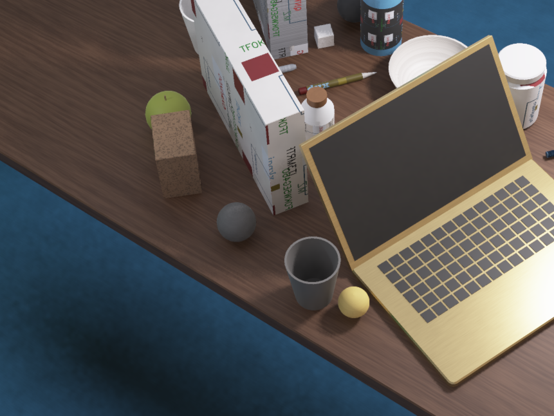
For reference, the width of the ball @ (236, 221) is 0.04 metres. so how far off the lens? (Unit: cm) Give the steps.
True size ≈ 4.0 cm (from the question)
Edge pixels: (217, 222), (255, 222)
Size in the image = 255 - 217 = 38 px
Focal length ≈ 1190 px
Depth = focal length × true size / size in the image = 1190 × 4.0 / 38 = 125.3 cm
